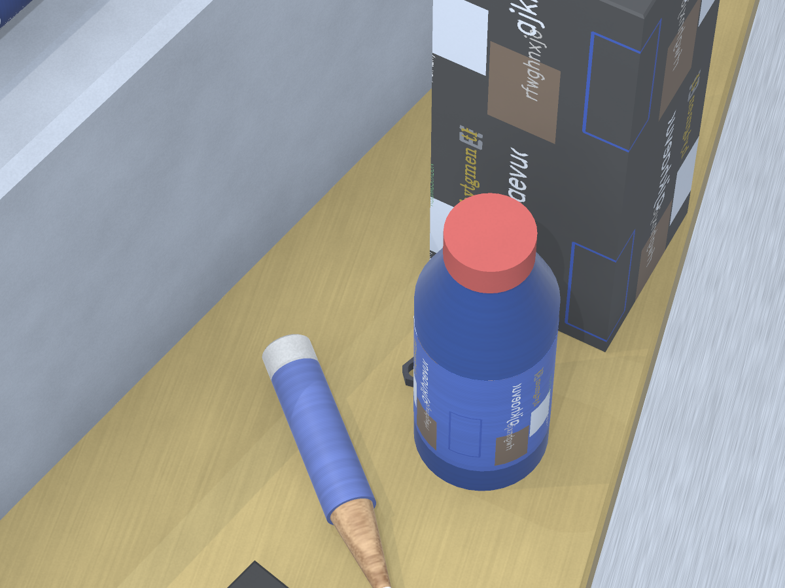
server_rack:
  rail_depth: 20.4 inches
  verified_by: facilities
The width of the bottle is 1.9 inches.
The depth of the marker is 39.5 inches.
